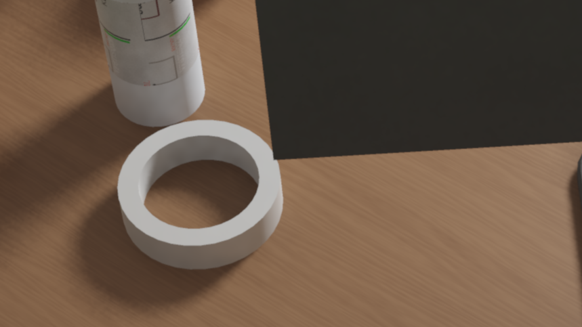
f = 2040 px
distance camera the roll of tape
1.25 m
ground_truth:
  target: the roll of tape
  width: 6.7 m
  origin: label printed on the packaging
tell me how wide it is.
I think there's been a mix-up: it looks like 0.1 m, not 6.7 m.
